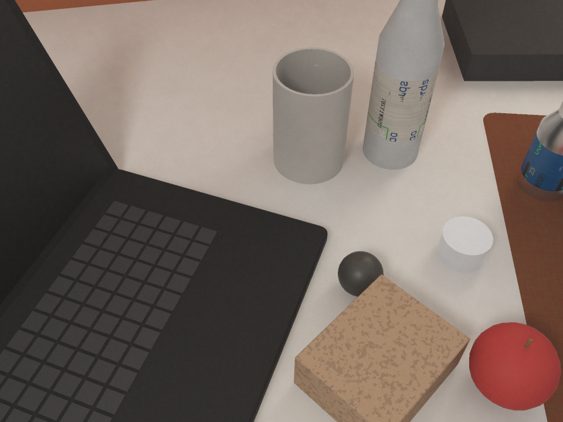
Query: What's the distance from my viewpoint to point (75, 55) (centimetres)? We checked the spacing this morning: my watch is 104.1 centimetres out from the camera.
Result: 76.2
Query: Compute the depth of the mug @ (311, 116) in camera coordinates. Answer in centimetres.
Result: 54.7
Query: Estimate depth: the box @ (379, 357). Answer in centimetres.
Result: 43.8
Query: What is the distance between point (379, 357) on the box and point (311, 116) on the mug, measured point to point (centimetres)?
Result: 22.8
